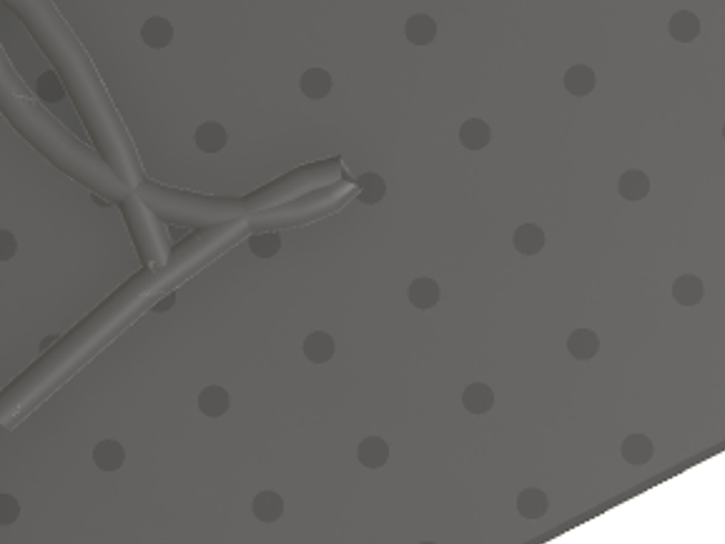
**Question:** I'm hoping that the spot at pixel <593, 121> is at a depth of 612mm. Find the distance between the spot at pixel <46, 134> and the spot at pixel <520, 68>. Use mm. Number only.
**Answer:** 80

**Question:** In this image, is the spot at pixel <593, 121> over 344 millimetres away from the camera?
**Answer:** Yes.

